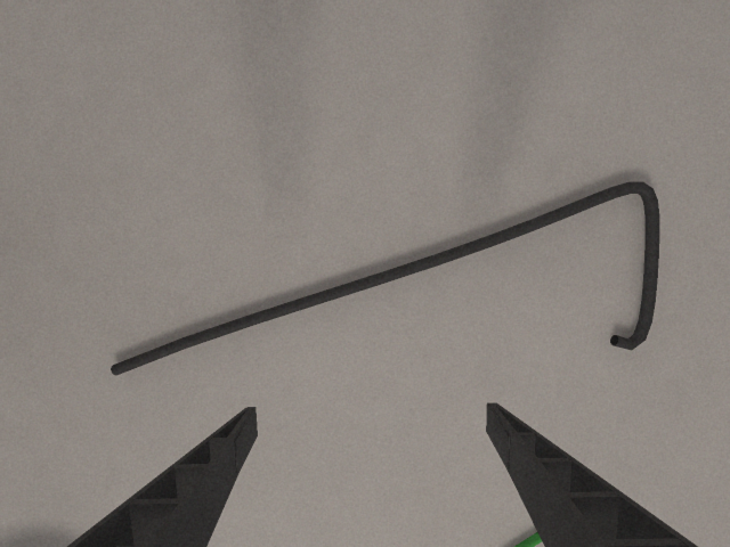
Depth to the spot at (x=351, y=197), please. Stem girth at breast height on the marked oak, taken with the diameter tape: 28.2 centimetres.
~21.4 centimetres
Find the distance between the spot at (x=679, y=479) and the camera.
~24.2 centimetres
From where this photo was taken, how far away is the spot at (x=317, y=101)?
~20.6 centimetres
